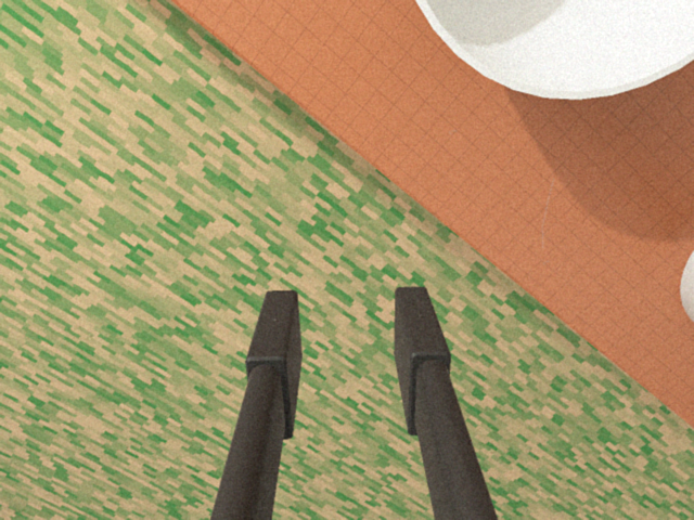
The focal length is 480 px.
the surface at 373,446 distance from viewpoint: 125.7 cm
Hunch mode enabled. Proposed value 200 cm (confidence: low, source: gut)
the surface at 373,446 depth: 125.7 cm
